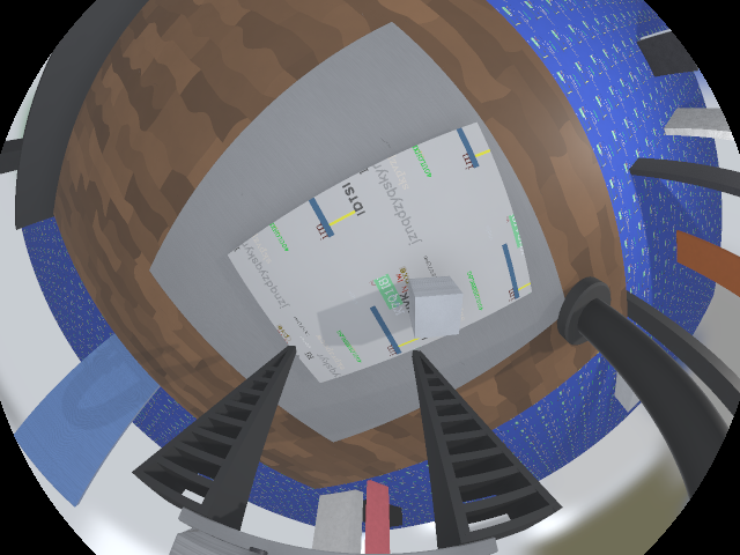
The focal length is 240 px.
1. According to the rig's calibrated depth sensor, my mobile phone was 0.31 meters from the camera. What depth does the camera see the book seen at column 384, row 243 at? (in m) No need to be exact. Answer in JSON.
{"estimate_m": 0.2}
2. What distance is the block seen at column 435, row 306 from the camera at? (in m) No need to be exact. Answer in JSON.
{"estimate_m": 0.17}
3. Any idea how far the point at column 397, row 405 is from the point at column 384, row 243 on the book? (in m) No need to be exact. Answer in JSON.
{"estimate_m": 0.21}
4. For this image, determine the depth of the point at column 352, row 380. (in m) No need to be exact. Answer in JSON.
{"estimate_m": 0.27}
